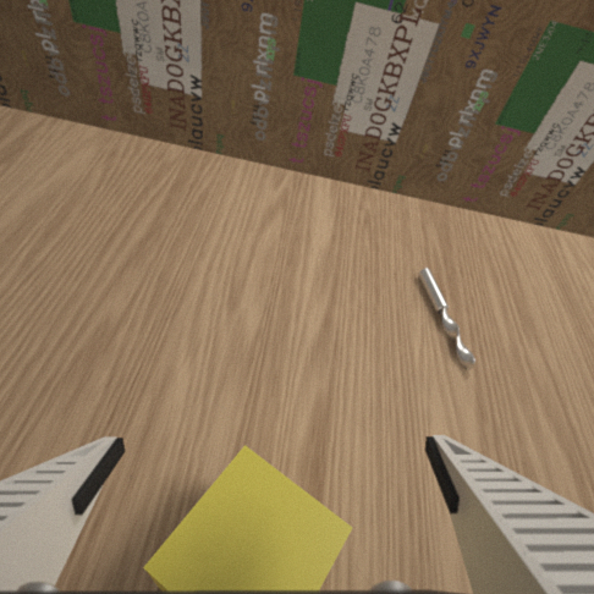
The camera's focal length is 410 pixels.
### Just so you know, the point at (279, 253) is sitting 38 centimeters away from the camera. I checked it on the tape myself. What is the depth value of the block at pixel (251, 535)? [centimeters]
Approx. 17.3 centimeters.

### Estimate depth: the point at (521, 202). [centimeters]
Approx. 74.3 centimeters.

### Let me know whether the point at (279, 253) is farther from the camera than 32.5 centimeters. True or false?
True.

